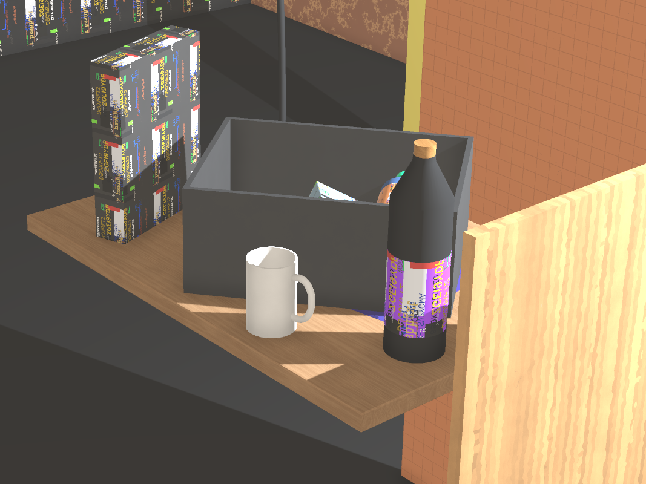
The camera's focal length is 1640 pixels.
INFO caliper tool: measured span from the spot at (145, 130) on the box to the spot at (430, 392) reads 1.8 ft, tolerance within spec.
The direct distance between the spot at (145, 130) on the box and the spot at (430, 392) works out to 1.8 ft.
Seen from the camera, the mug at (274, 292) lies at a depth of 6.2 ft.
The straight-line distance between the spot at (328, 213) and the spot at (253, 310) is 0.5 ft.
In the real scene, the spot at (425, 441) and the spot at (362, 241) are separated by 3.4 ft, point to point.
